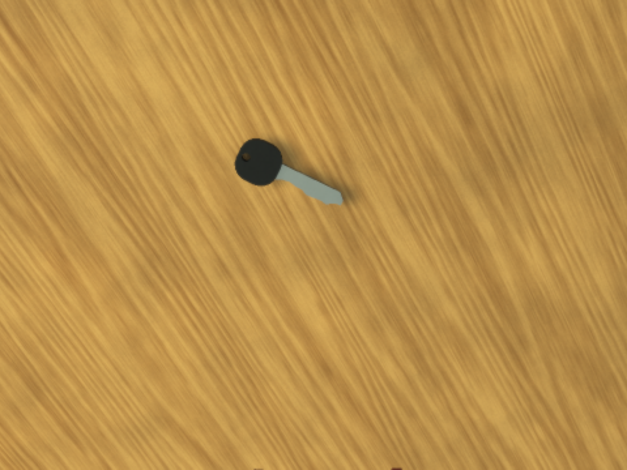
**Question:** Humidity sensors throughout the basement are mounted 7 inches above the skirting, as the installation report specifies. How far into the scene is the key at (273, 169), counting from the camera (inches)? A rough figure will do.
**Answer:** 13 inches

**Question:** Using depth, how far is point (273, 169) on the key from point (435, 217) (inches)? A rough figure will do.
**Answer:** 3 inches

